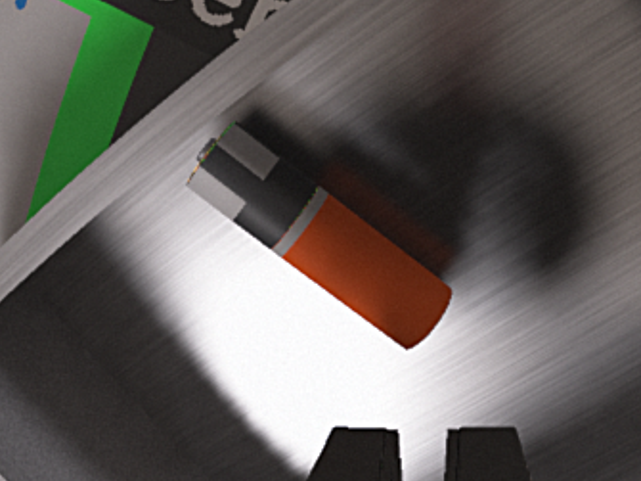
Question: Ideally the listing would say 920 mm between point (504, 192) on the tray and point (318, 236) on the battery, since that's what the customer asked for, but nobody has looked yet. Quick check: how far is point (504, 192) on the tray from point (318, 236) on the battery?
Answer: 35 mm

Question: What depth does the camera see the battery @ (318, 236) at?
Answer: 139 mm

